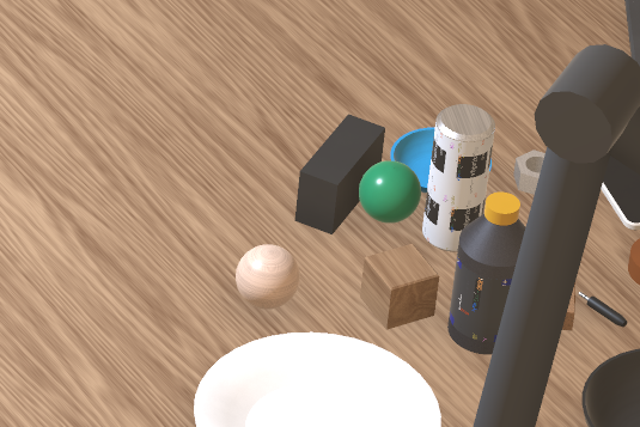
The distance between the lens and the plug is 12 ft.
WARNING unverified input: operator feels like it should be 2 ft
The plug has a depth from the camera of 12 ft.
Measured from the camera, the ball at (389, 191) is 12 ft away.
